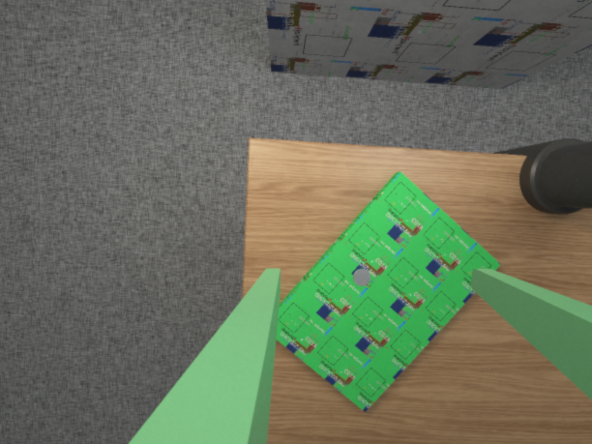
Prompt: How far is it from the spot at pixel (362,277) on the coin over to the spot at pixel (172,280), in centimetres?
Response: 86.4 cm

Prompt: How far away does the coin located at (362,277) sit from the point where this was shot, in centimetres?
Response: 38 cm

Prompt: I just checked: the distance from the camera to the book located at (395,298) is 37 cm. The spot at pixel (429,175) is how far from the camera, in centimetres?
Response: 37.4 cm

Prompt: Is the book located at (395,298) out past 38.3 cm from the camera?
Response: No

